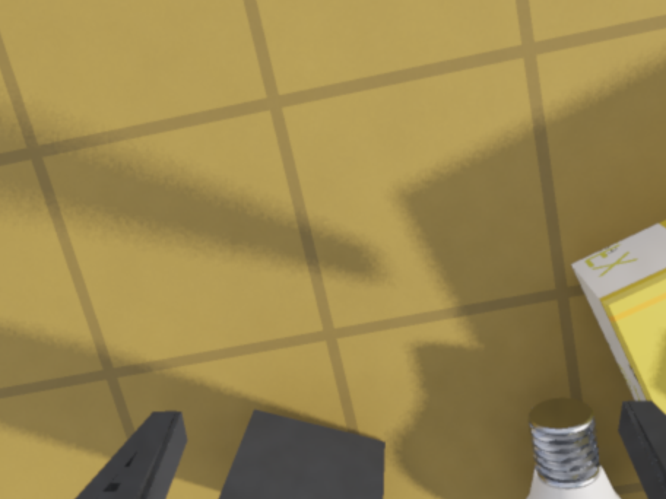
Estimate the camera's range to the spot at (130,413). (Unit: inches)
about 6.5 inches
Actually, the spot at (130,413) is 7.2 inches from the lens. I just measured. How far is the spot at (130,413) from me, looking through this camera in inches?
7.2 inches
